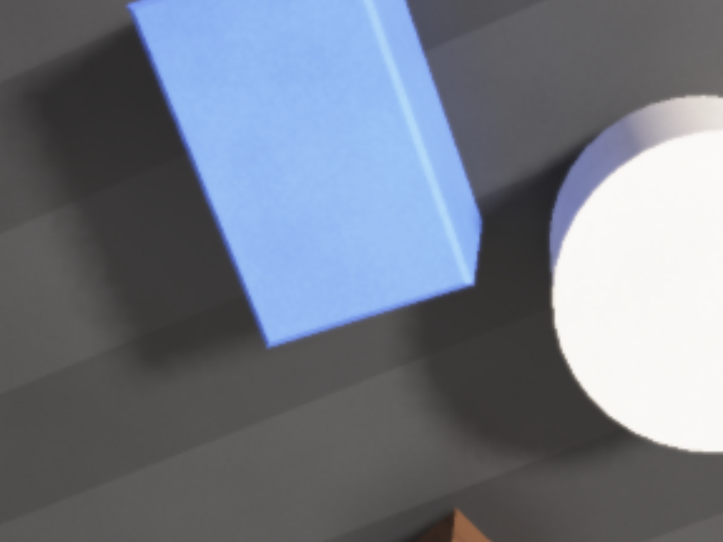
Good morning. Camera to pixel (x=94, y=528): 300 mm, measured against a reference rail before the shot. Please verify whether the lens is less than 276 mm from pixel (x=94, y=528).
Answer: no
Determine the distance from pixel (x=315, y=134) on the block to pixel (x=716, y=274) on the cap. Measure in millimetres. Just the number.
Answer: 80
